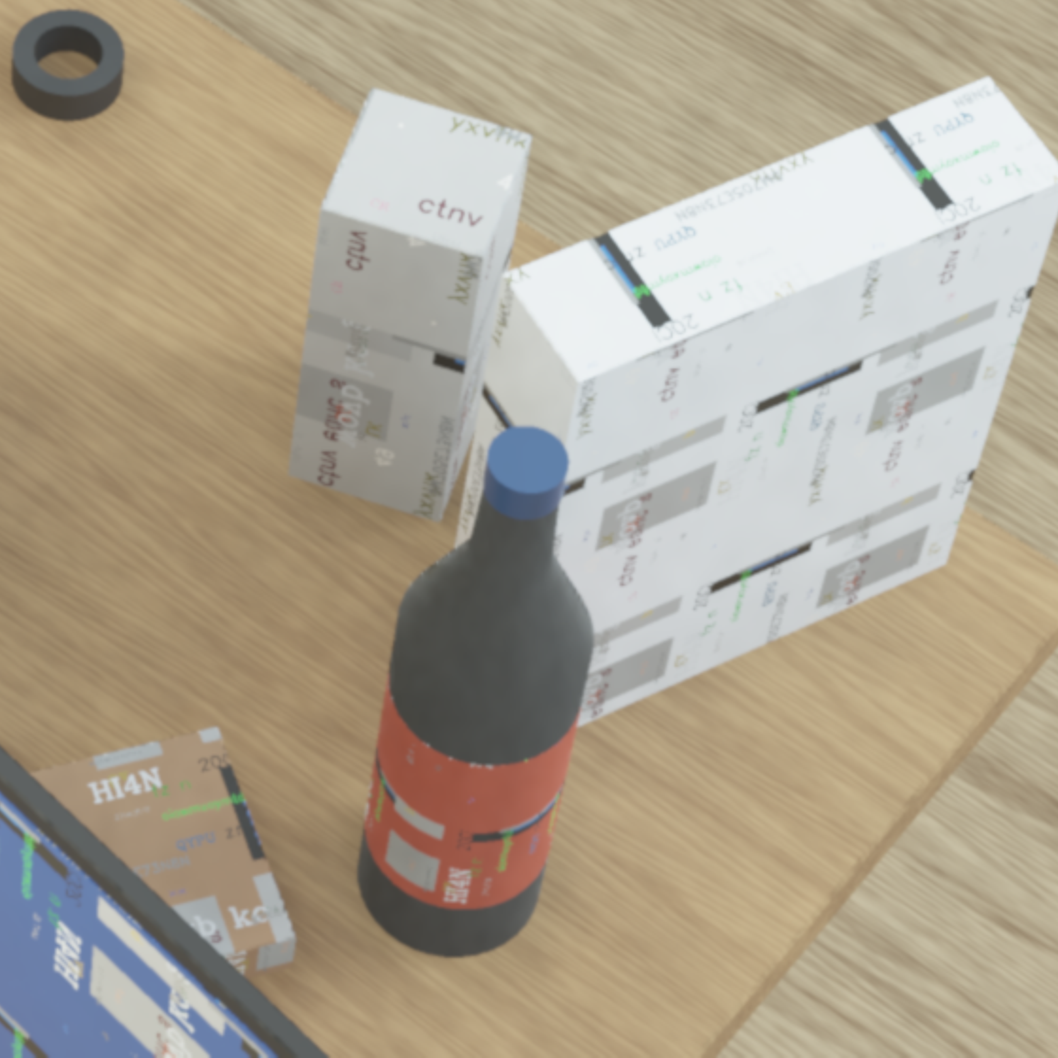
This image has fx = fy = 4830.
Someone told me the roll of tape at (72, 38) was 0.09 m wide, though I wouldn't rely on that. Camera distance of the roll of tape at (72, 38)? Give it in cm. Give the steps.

True size: about 5.1 cm
Endpoints: (12, 65), (123, 65)
Size in the image = 123 - 12 = 111 px
Depth = focal length * true size / size in the image = 4830 * 5.1 / 111 = 221.9 cm
